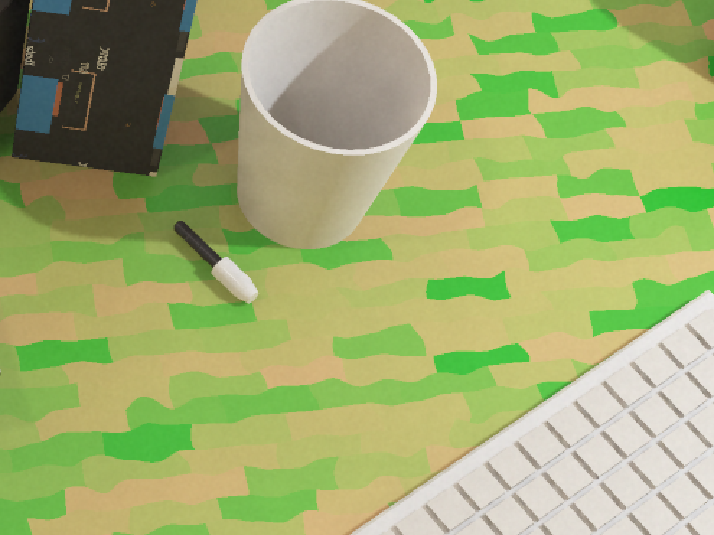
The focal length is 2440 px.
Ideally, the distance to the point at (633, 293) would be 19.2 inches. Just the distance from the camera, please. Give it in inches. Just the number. 47.6
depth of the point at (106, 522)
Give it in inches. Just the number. 42.7
